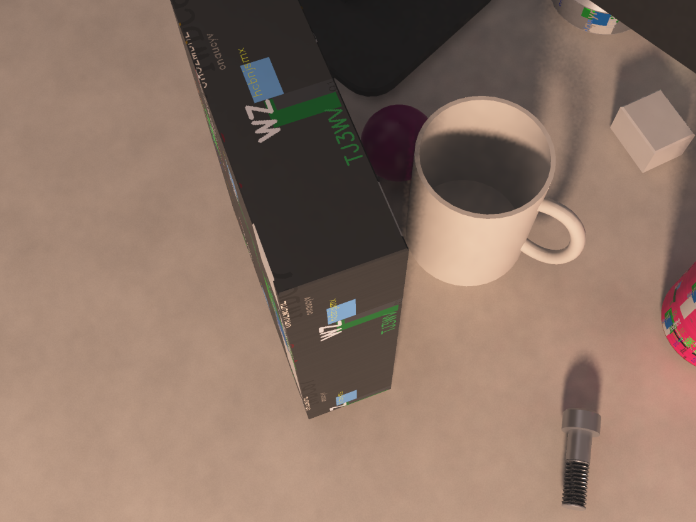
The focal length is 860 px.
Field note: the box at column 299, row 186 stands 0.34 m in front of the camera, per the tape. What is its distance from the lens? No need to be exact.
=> 0.34 m
